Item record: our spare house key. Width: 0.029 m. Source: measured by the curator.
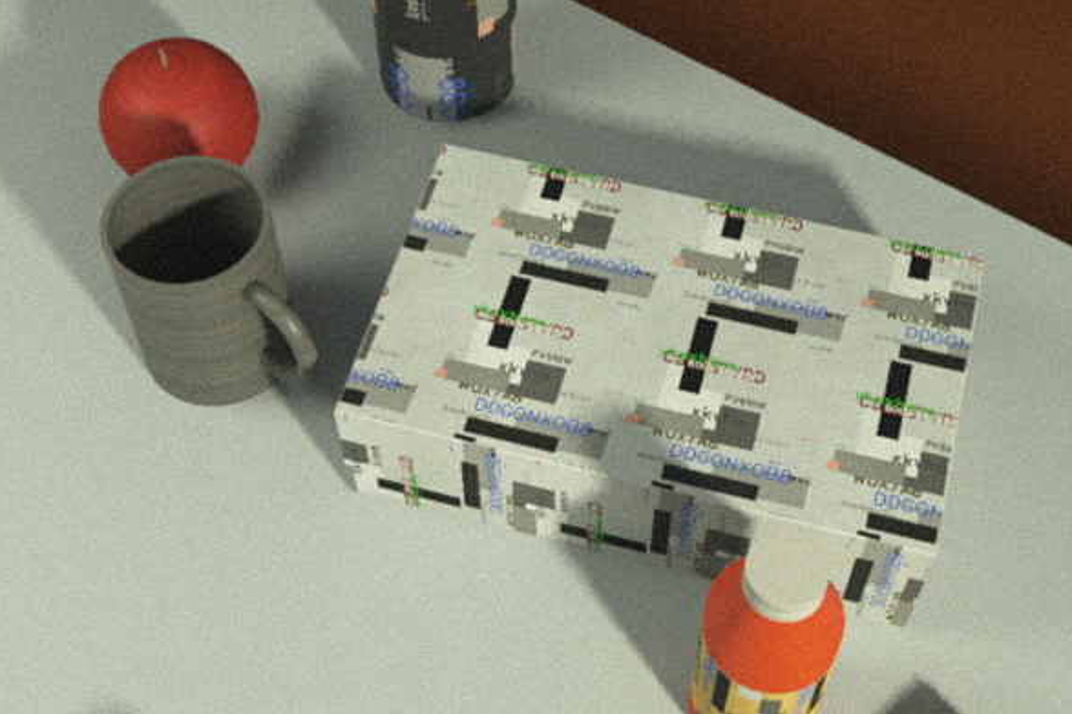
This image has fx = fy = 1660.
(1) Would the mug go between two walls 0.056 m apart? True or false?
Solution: False.
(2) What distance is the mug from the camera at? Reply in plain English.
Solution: The camera depth at the mug is 0.727 m.
